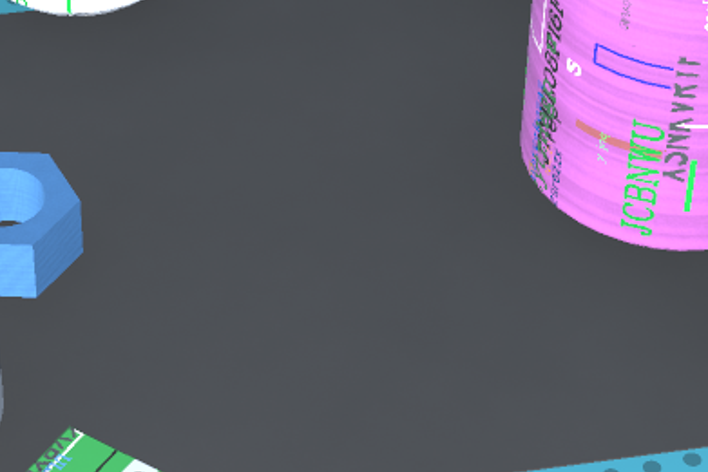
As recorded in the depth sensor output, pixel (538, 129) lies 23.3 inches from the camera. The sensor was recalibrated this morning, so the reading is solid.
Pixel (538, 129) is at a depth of 23.3 inches.
